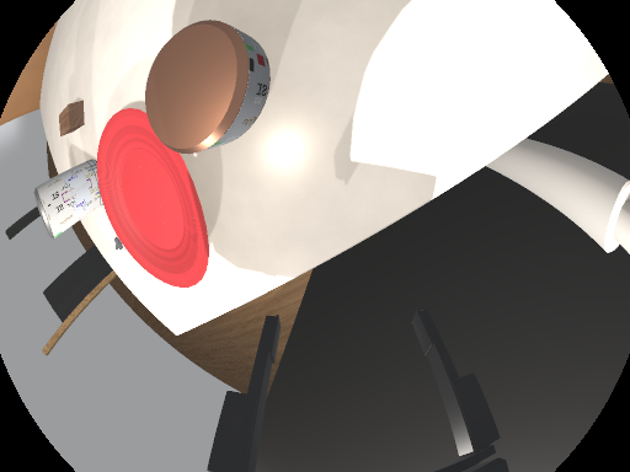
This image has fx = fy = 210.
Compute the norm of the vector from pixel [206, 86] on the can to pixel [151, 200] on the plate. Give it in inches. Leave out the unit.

5.9

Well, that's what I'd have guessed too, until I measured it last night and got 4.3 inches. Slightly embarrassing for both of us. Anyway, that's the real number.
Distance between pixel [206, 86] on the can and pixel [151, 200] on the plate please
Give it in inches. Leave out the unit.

4.3

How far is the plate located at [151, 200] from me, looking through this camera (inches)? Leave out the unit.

4.8

